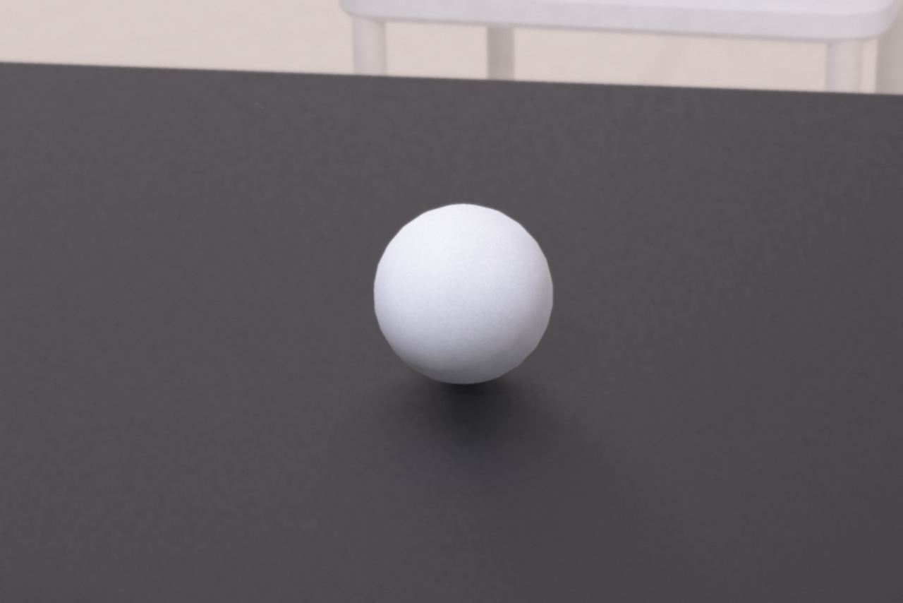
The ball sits 467 millimeters from the camera.
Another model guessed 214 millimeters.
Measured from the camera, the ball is 467 millimeters away.
